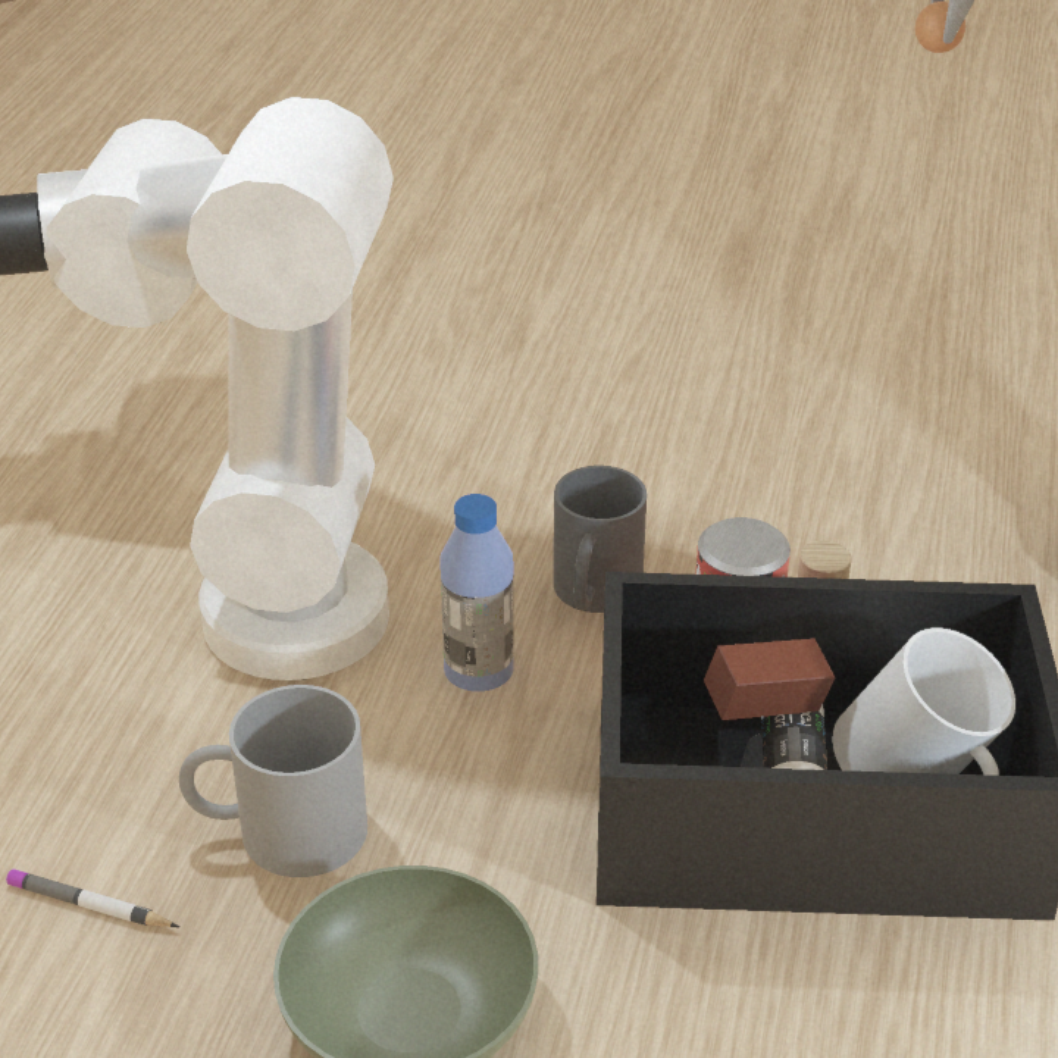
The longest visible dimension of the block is 0.08 m.
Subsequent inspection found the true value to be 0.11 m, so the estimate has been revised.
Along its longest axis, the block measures 0.11 m.
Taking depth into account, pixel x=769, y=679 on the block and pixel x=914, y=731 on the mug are 0.13 m apart.
